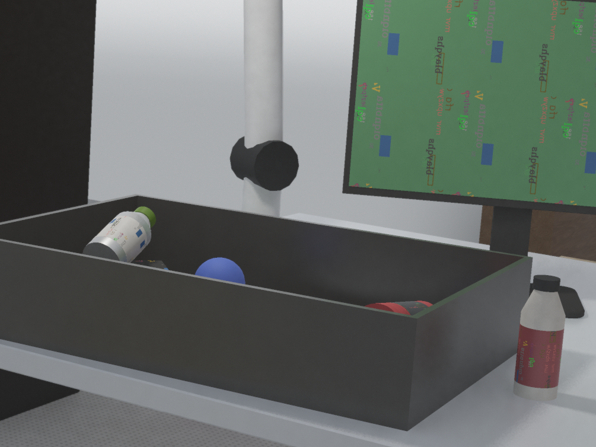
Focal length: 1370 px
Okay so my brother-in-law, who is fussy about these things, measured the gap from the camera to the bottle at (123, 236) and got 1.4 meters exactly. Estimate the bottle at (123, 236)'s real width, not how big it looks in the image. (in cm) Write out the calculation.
Distance from the camera: about 140.0 cm (from the question)
Edges: (108, 224), (138, 253)
Span in pixels = sqrt((138 - 108)^2 + (253 - 224)^2) = 42 px
True span = distance from the camera * span in pixels / focal length = 140.0 * 42 / 1370 = 4.3 cm
